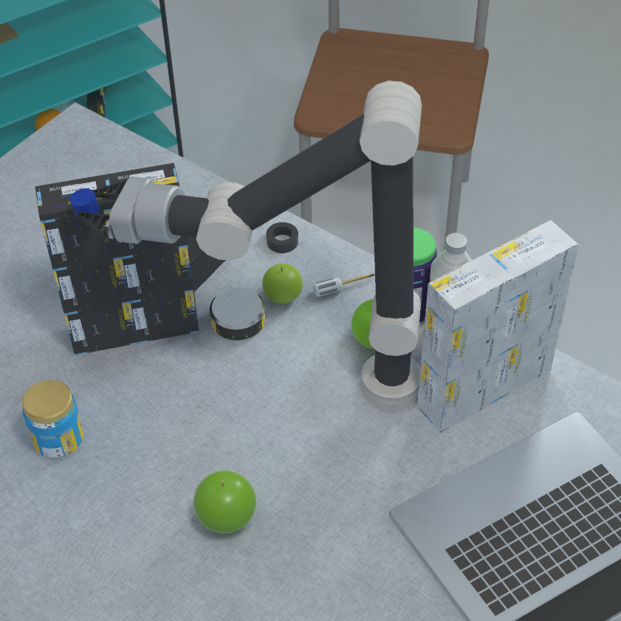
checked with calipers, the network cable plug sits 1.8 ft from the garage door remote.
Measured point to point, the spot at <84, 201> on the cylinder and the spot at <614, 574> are 2.7 ft apart.
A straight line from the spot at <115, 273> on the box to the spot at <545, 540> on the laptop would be 2.3 ft long.
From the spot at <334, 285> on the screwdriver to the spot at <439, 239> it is 4.8 ft.
